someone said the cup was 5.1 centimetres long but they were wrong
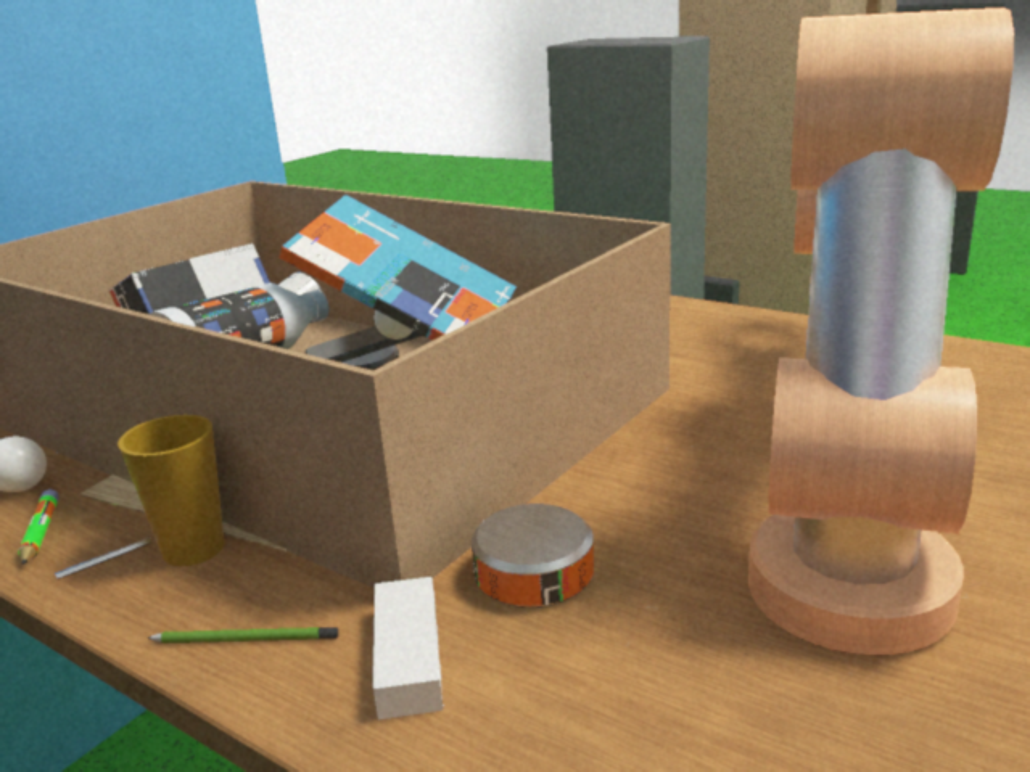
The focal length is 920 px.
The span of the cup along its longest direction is 11.3 centimetres.
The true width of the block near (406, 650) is 3.8 centimetres.
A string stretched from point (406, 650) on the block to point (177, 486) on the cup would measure 22.2 centimetres.
